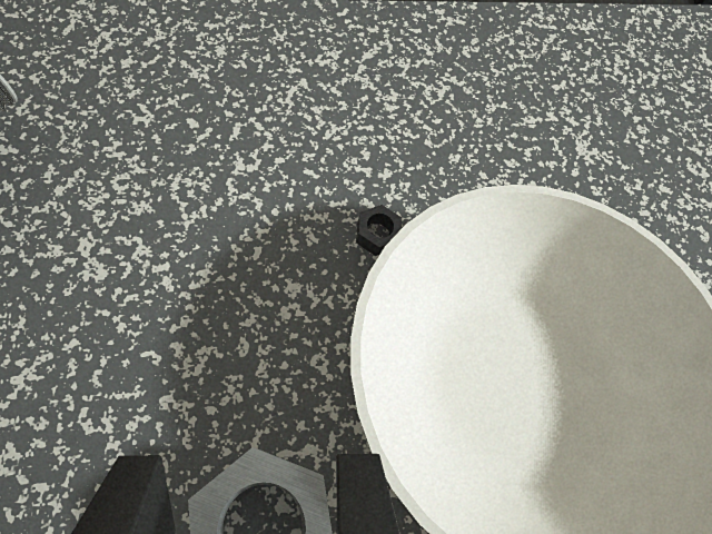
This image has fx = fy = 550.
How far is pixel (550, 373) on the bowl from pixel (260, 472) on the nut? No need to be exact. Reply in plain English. The vector from pixel (550, 373) on the bowl to pixel (260, 472) on the nut has a length of 0.11 m.
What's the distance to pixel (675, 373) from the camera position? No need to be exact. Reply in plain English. The range from the camera to pixel (675, 373) is 0.19 m.
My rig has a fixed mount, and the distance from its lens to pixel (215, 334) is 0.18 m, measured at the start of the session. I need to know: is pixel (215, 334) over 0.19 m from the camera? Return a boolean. False
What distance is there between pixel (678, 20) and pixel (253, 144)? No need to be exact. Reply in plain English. Pixel (678, 20) and pixel (253, 144) are 0.22 m apart.
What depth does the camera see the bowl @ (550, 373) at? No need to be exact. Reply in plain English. The range from the camera to the bowl @ (550, 373) is 0.19 m.
